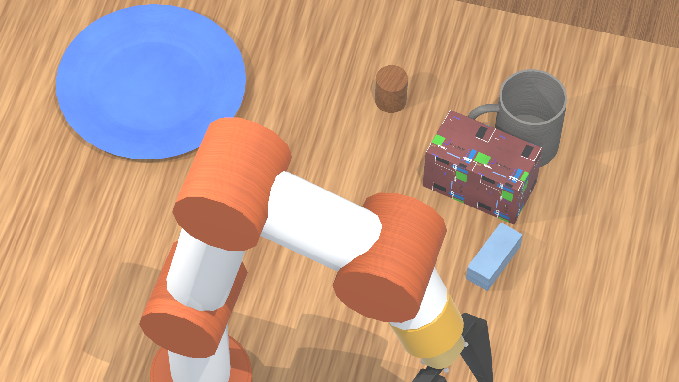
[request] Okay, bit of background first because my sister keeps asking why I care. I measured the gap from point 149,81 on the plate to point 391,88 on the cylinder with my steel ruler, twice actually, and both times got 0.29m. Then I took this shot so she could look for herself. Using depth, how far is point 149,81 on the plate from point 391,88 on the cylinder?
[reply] It's 0.29m, as stated.
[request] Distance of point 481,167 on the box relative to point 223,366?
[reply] 0.38m
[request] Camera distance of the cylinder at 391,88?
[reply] The depth is 2.44m.
